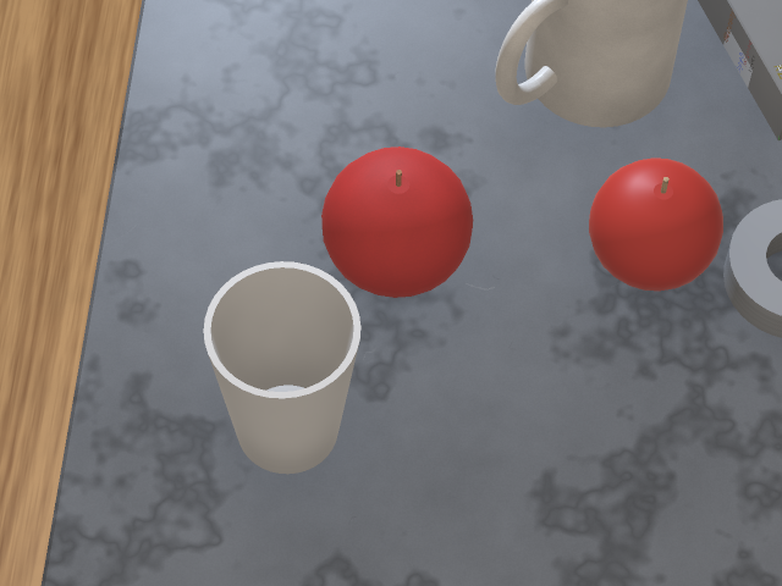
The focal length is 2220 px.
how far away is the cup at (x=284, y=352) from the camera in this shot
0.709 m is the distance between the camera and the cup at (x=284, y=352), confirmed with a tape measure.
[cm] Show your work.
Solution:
Depth = 70.9 cm (your figure)
No estimate is needed, so the answer is 70.9 cm.
